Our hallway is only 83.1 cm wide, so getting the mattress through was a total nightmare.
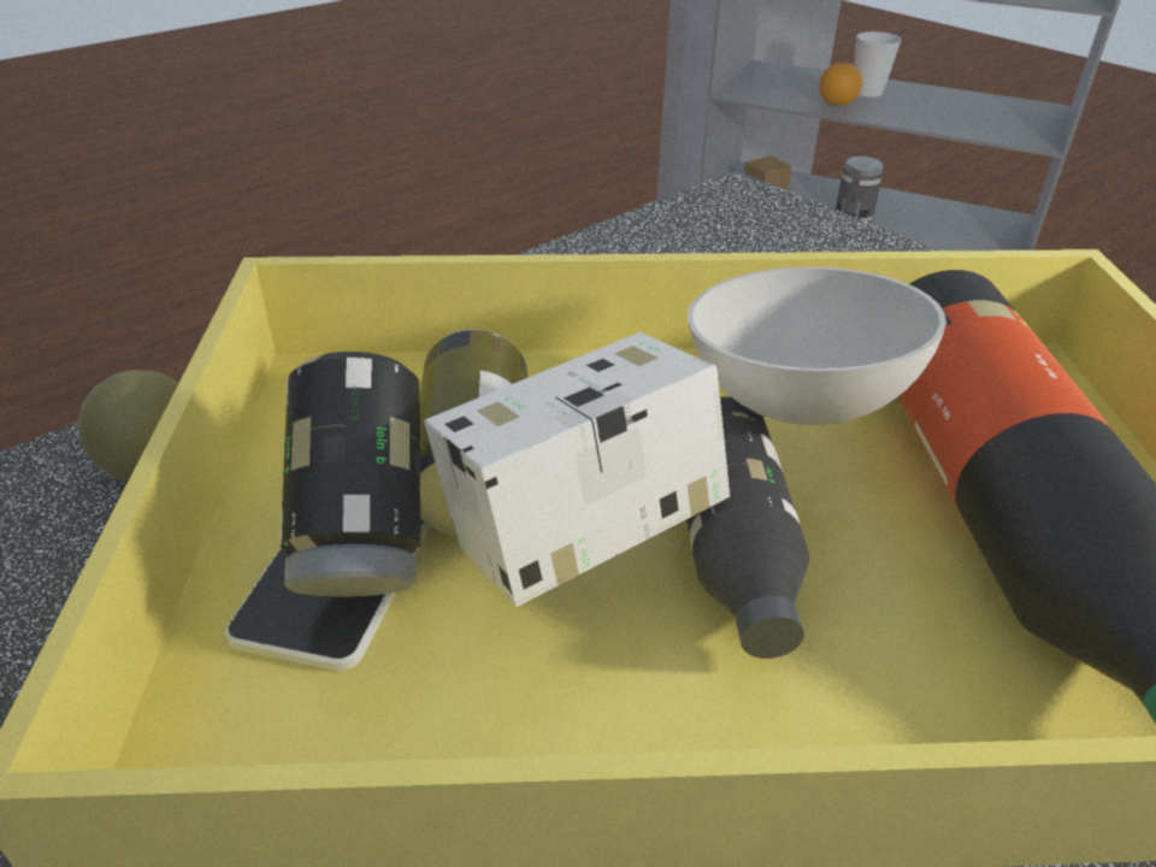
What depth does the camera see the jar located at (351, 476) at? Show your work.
Real span ≈ 6.4 cm
Endpoints: (283, 473), (419, 473)
Span in the image = 419 − 283 = 136 px
Focal length ≈ 920 px
Distance = focal length × real span ÷ span in the image = 920 × 6.4 ÷ 136 = 43.3 cm
